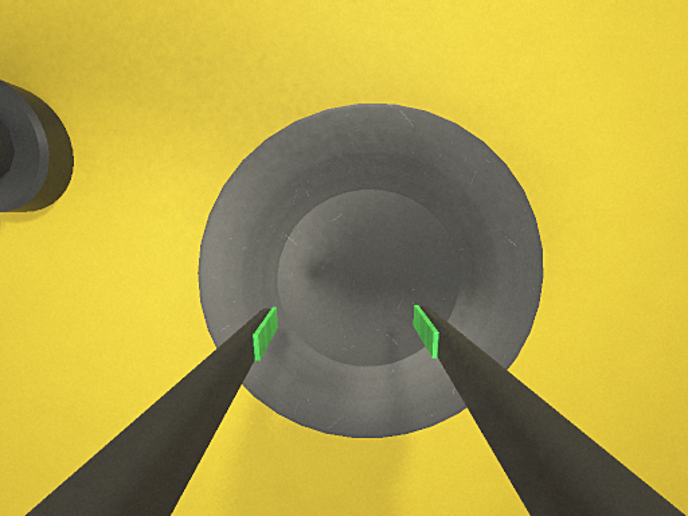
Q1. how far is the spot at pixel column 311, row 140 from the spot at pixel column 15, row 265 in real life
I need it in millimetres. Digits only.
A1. 255

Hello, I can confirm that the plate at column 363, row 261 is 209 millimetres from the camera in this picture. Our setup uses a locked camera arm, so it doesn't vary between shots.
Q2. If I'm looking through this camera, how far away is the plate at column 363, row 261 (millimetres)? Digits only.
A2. 209

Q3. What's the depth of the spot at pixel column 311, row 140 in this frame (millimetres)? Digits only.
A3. 181

